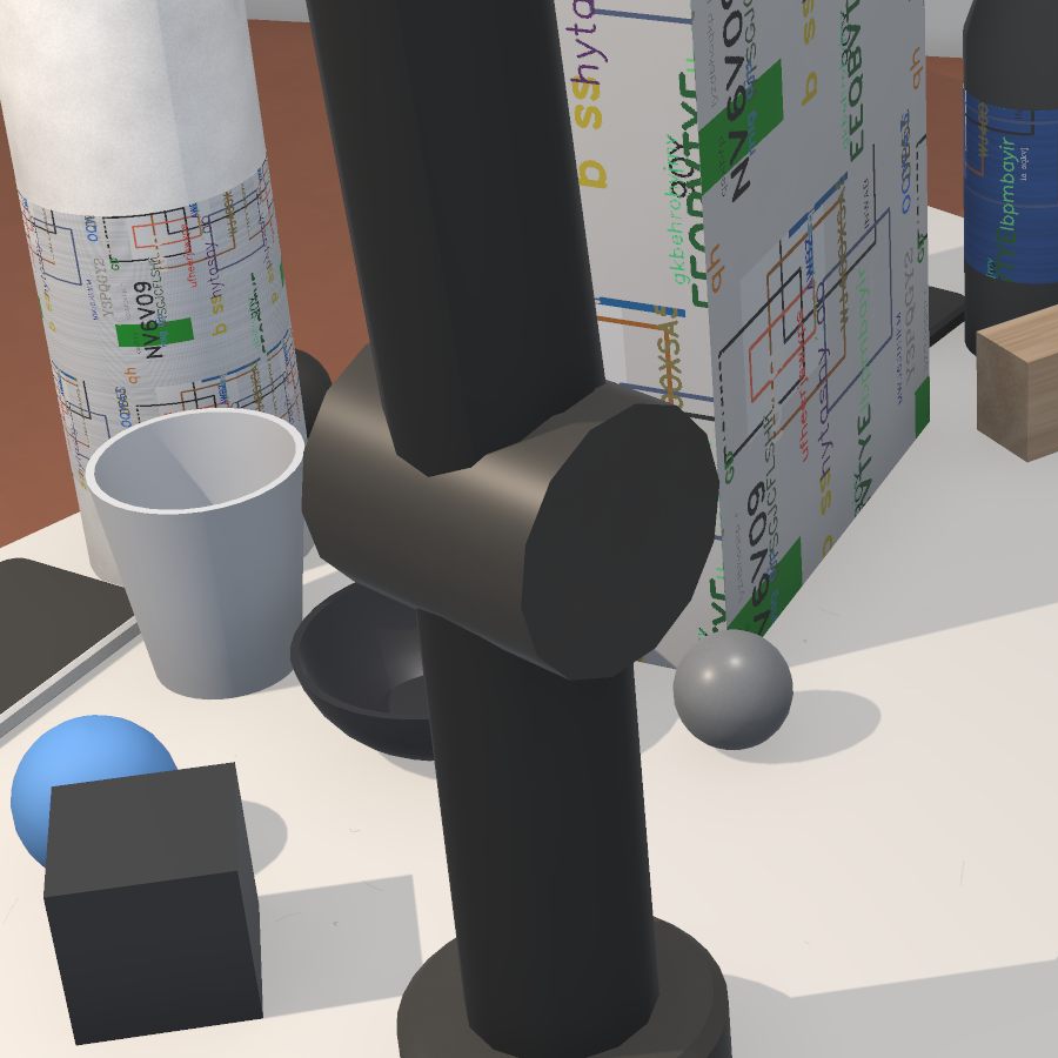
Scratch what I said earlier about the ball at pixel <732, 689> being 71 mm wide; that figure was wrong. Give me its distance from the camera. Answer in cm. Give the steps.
True size ≈ 3.9 cm
Opposite edges: (674, 690), (792, 690)
Size in the image = 792 - 674 = 118 px
Focal length ≈ 2760 px
Distance from the camera = focal length * true size / size in the image = 2760 * 3.9 / 118 = 91.2 cm
